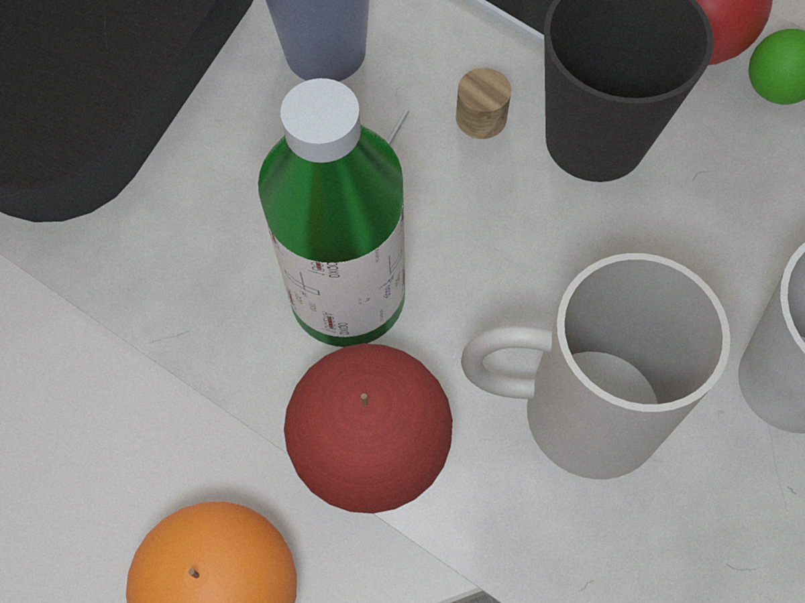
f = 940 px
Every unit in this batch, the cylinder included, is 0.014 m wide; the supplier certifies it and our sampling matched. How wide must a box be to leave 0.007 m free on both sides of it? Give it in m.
0.028 m.
